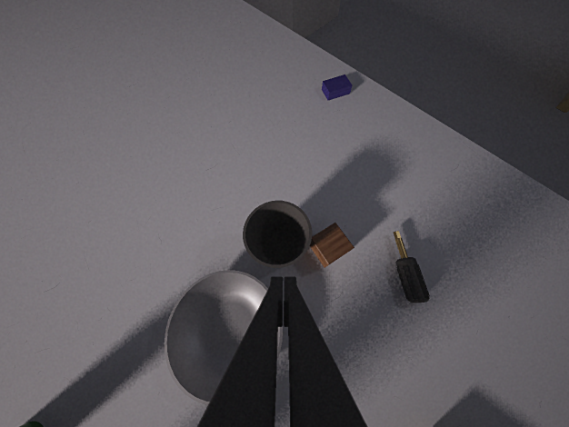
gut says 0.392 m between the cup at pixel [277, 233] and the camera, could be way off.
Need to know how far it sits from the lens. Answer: It's roughly 0.303 m from the lens.
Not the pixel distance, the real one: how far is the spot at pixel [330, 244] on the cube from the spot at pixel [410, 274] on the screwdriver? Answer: Just about 0.106 m.
